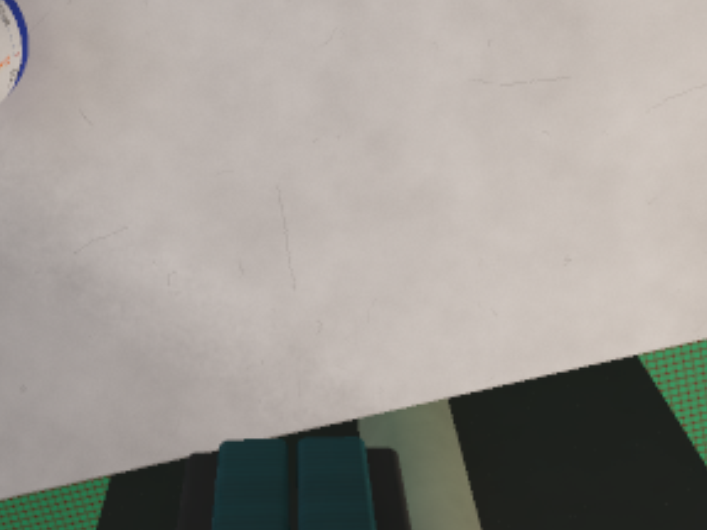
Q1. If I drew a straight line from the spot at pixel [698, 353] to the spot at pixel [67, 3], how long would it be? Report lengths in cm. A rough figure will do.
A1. 113cm

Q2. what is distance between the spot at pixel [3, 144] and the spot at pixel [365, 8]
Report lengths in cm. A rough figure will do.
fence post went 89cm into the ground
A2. 17cm

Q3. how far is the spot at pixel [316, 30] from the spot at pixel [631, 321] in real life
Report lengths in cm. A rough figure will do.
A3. 20cm

